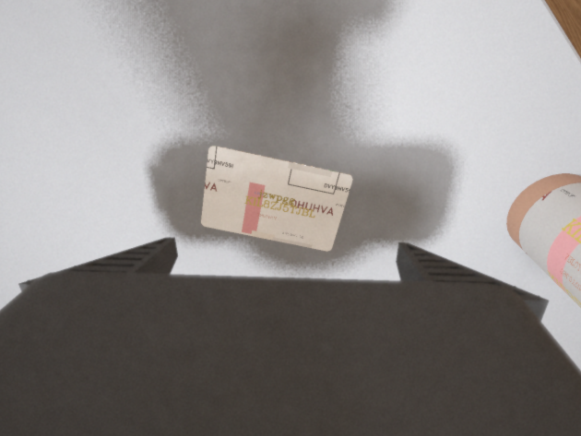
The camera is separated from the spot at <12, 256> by 25 centimetres.
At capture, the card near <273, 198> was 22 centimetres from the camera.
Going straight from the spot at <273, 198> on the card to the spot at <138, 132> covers 8.6 centimetres.
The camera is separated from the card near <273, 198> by 22 centimetres.
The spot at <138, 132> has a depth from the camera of 20.6 centimetres.
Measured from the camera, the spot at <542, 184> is 20.3 centimetres away.
